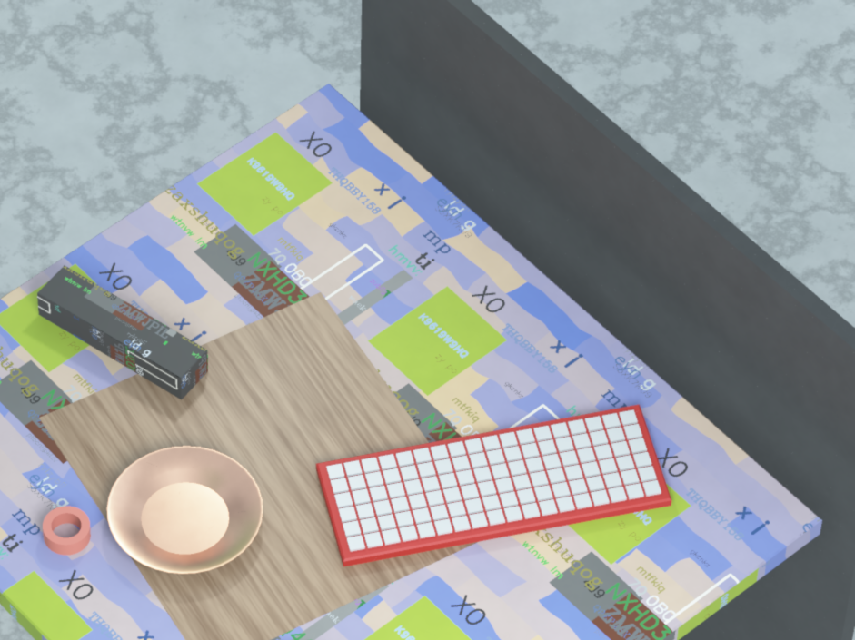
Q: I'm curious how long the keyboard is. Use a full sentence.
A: The span of the keyboard along its longest direction is 1.2 ft.
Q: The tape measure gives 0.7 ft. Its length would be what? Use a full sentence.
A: The longest visible dimension of the keyboard is 0.7 ft.
